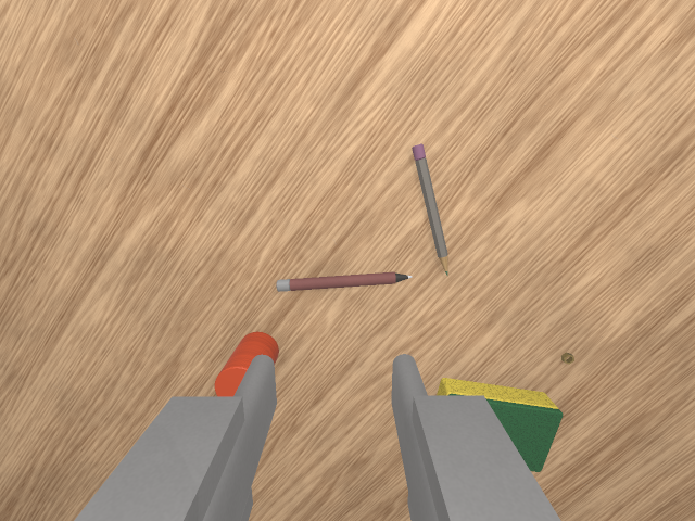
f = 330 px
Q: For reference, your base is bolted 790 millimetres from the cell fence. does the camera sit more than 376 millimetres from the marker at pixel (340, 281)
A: No.
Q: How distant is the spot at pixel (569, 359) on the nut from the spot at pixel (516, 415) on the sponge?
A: 81 millimetres.
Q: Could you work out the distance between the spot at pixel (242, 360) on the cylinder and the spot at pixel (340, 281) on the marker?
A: 109 millimetres.
